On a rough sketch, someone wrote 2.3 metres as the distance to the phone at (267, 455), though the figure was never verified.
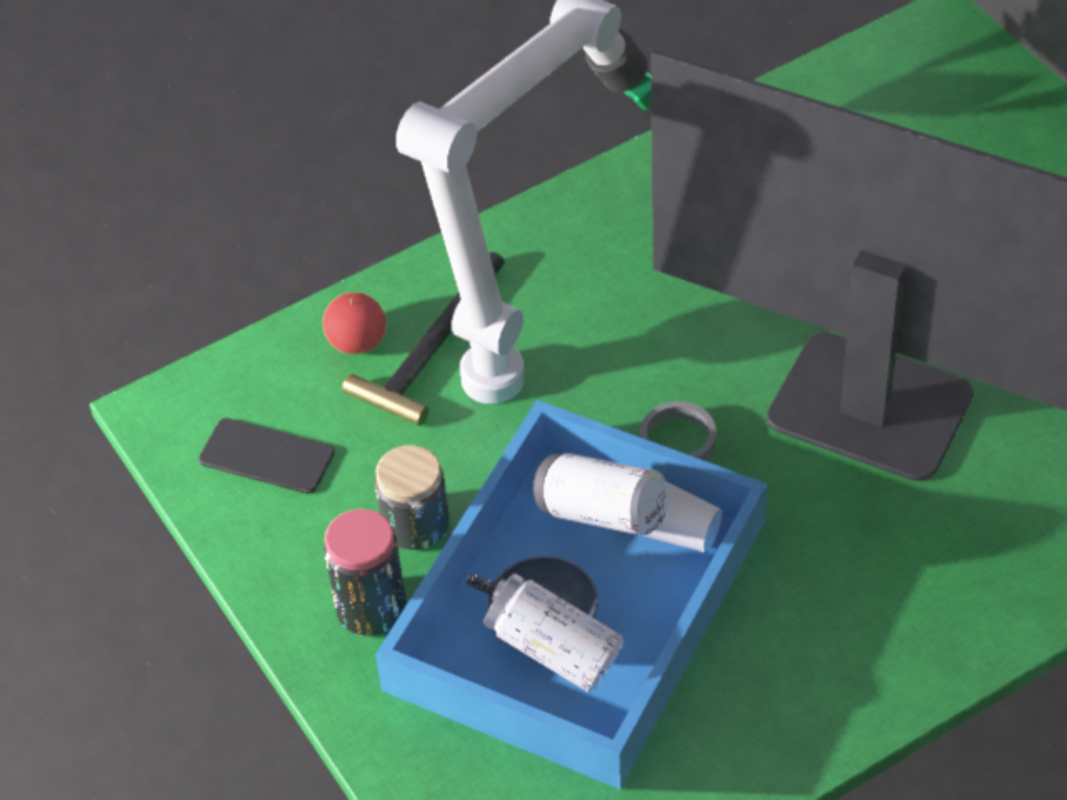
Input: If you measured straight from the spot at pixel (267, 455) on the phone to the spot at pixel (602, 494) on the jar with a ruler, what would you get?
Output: Close to 0.46 metres.
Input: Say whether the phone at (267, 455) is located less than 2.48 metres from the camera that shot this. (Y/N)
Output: N
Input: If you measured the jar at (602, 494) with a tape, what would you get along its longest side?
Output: 0.16 metres end to end.
